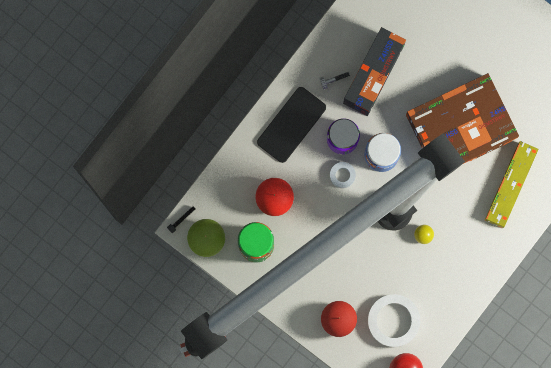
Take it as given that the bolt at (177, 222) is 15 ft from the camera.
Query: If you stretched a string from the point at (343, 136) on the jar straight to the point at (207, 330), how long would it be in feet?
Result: 2.1
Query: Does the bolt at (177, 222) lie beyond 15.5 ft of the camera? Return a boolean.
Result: False
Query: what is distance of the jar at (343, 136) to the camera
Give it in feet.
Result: 14.8
